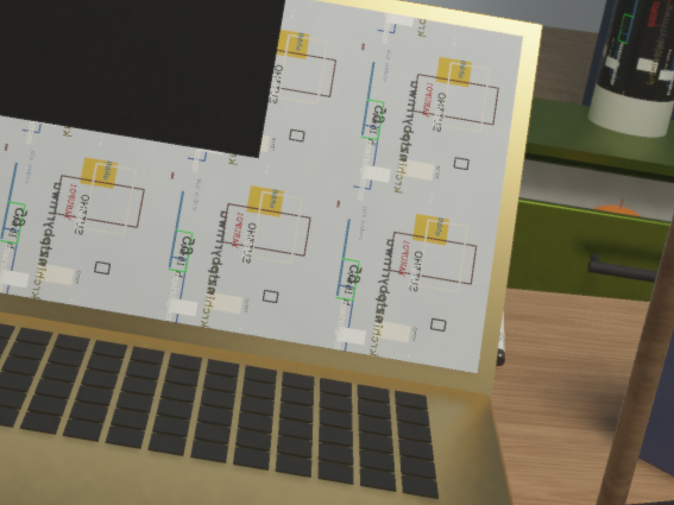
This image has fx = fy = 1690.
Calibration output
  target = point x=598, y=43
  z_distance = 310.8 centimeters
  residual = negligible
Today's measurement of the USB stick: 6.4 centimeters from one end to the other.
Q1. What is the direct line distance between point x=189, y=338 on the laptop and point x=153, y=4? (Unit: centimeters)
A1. approx. 31.7 cm

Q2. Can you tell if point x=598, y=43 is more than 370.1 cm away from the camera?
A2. no

